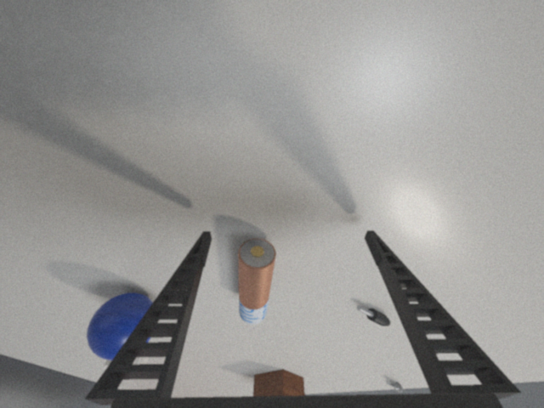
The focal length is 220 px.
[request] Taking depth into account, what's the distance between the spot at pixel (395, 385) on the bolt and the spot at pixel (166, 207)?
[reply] It comes to 40.7 centimeters.
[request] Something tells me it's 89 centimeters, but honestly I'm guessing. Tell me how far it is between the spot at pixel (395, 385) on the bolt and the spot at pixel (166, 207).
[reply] About 40.7 centimeters apart.
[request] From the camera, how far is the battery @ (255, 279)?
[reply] It's about 12.1 centimeters away.
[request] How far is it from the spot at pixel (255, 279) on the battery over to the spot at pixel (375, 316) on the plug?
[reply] Approximately 11.9 centimeters.
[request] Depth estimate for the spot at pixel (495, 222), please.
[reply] The camera is 11.9 centimeters from the spot at pixel (495, 222).
